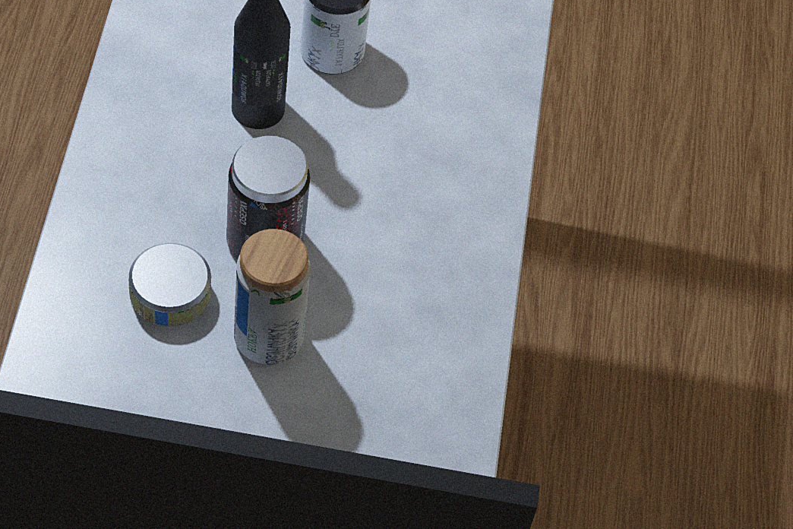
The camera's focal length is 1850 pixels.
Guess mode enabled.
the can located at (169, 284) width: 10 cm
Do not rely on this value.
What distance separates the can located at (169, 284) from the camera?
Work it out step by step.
Real size ~ 8.4 cm
Edge pixels: (128, 284), (210, 284)
Apparent size = 210 - 128 = 82 px
Distance from the camera = focal length * real size / apparent size = 1850 * 8.4 / 82 = 189.5 cm
